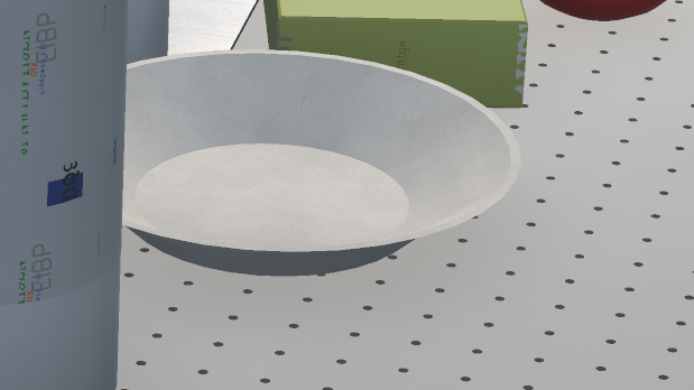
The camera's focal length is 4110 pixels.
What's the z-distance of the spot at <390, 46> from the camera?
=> 1261 millimetres
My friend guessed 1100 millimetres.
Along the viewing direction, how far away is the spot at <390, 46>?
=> 1261 millimetres
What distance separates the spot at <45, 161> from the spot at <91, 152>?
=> 15 millimetres
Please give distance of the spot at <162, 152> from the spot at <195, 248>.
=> 82 millimetres
